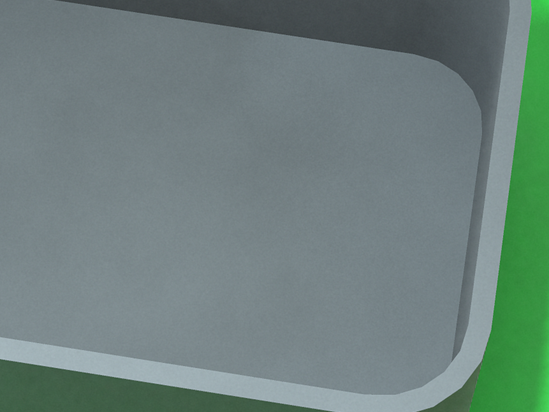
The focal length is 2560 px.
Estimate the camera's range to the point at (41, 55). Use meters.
about 0.78 meters
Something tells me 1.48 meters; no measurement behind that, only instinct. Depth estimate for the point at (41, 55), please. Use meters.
about 0.78 meters
